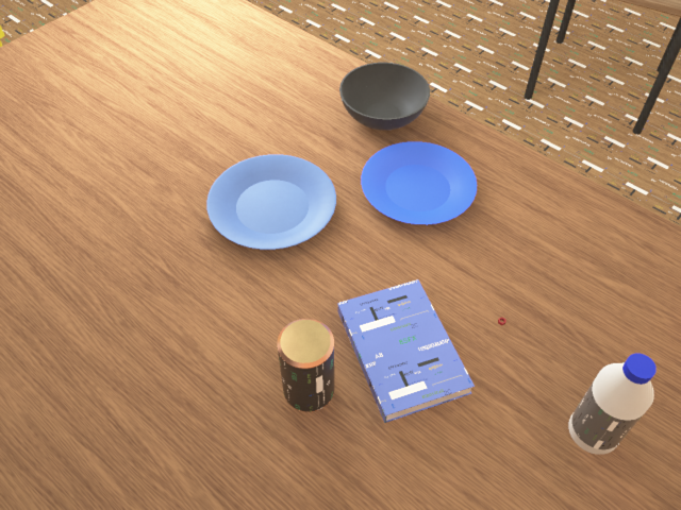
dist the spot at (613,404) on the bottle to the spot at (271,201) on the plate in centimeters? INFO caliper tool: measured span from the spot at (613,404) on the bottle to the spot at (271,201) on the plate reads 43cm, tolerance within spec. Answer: 43
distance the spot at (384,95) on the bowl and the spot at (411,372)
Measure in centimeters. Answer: 42.4
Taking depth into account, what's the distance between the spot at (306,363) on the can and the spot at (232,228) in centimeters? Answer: 24.7
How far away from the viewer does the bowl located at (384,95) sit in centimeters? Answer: 90.1
